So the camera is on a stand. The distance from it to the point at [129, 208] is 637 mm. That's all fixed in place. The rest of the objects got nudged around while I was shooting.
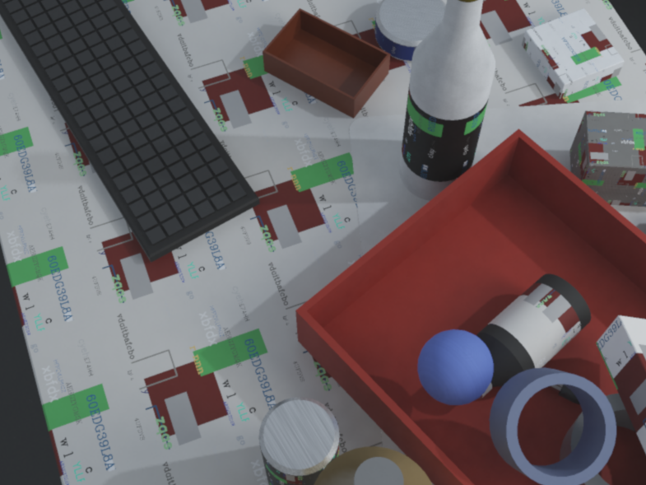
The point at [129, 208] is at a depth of 637 mm.
